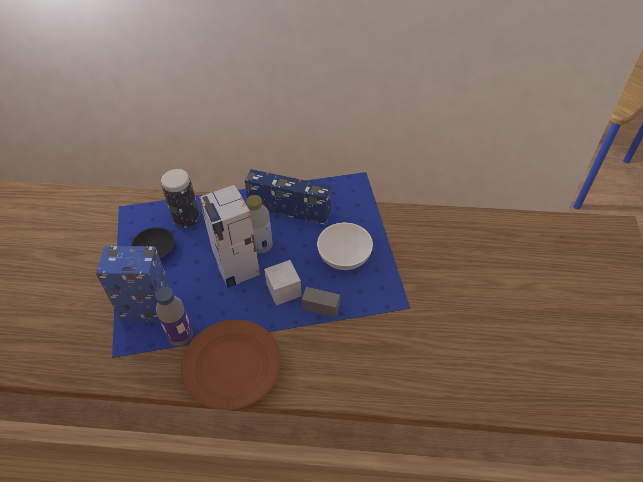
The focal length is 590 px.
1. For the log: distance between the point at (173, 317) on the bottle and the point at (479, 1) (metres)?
0.935 metres
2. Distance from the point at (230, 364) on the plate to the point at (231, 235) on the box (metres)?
0.24 metres
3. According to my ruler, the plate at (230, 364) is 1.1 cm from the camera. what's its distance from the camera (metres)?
That 1.1 cm doesn't fit this picture. I'd estimate 1.1 metres.
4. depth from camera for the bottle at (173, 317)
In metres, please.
1.055 metres
